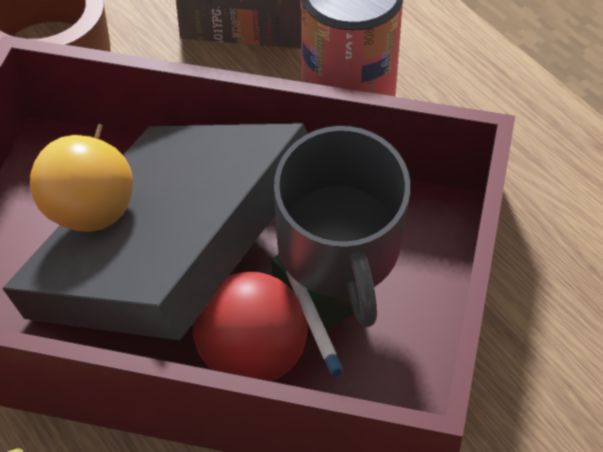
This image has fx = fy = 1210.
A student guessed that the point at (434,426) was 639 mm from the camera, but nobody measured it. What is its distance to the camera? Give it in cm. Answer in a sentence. That's 68.6 centimetres.
